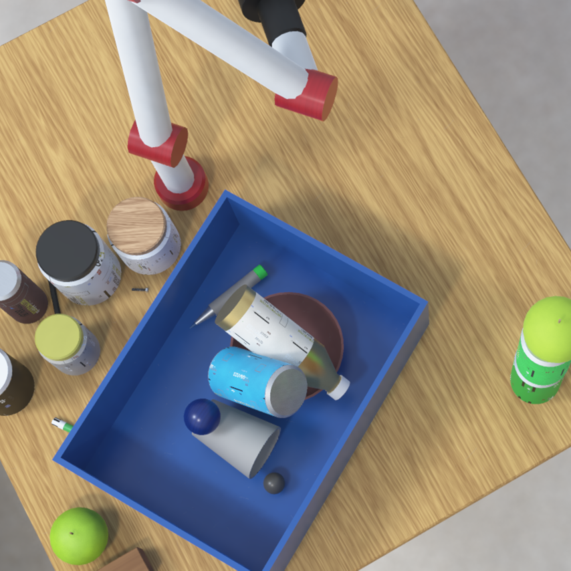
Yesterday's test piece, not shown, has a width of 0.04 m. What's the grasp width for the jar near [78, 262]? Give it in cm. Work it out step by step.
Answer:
Depth ≈ 180.6 cm
Edge pixels: (54, 286), (102, 238)
Size in the image = √((102 - 54)² + (286 - 238)²) = 68 px
Focal length ≈ 1420 px
Actual size = depth · size in the image / focal length = 180.6 · 68 / 1420 = 8.6 cm
